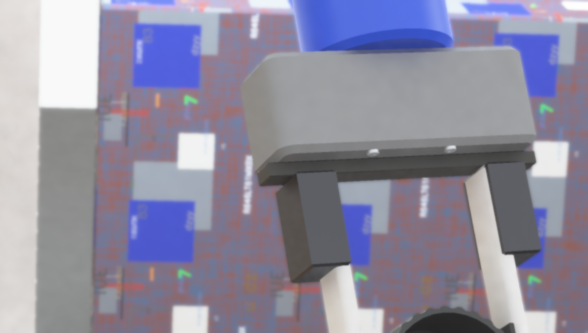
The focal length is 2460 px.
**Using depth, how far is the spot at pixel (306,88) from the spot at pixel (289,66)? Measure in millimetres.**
11

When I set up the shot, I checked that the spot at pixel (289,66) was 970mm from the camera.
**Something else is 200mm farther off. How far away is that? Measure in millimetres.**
1170

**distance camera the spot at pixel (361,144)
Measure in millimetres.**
971

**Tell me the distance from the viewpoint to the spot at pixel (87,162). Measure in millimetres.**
5336

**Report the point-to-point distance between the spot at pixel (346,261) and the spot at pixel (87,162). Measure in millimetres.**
4403

